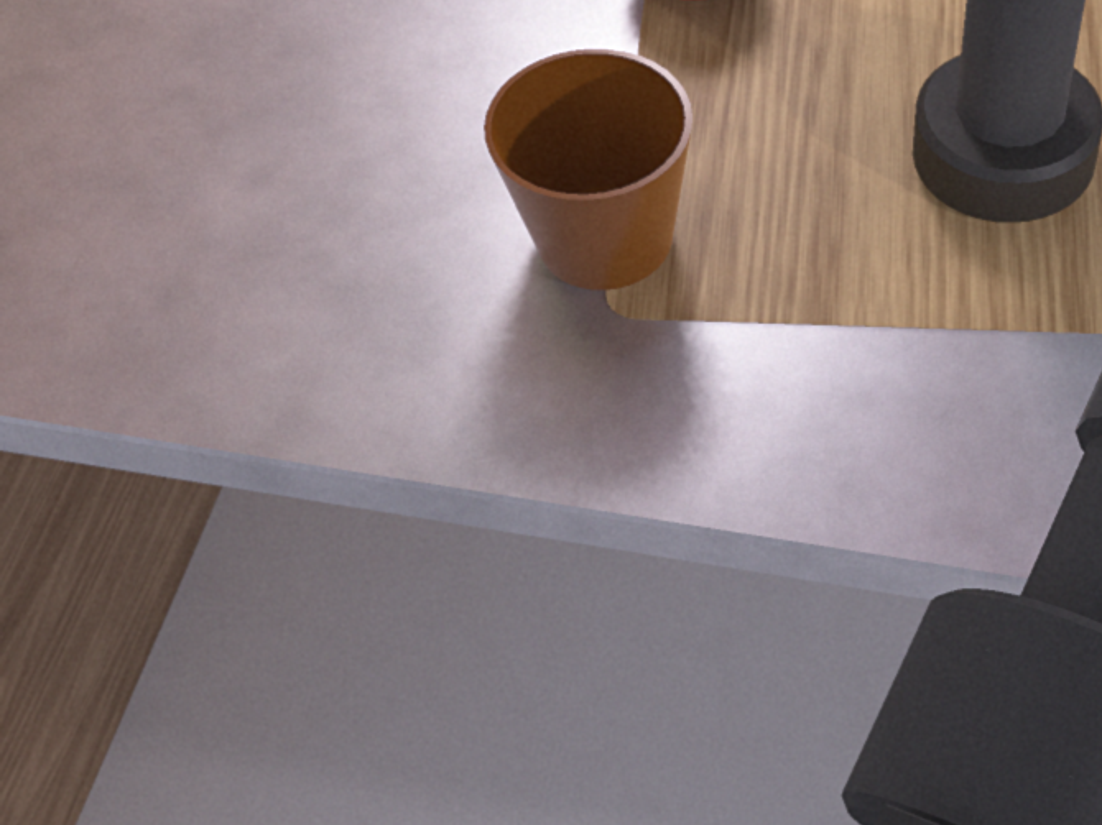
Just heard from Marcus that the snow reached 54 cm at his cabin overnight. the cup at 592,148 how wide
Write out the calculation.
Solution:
Depth ~ 74.9 cm
Edge pixels: (515, 206), (691, 119)
Span in the image = sqrt((691 - 515)**2 + (206 - 119)**2) = 196 px
Focal length ~ 1740 px
Real span = depth * span in the image / focal length = 74.9 * 196 / 1740 = 8.4 cm
